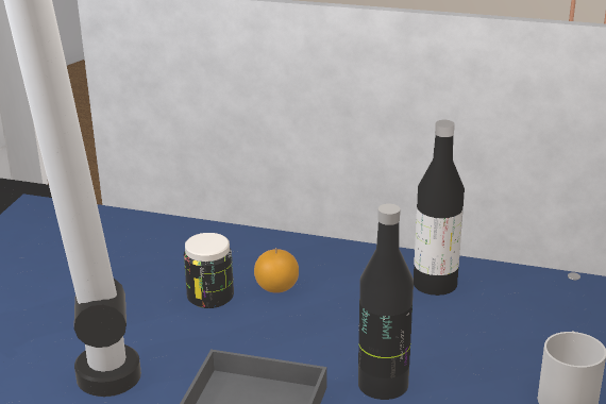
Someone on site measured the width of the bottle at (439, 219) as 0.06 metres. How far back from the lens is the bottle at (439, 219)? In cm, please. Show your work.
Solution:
Physical size = 6.0 cm (your figure)
Opposite edges: (416, 206), (463, 209)
Apparent size = √((463 − 416)² + (209 − 206)²) = 47 px
Focal length ≈ 1060 px
Depth = focal length × physical size / apparent size = 1060 × 6.0 / 47 = 135.3 cm
